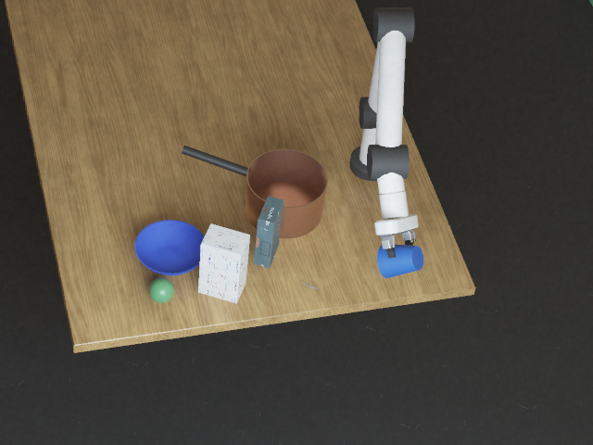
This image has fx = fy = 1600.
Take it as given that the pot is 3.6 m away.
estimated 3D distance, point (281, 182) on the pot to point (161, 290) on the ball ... 0.4 m
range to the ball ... 3.3 m
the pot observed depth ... 3.6 m
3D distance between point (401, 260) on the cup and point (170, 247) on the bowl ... 0.5 m
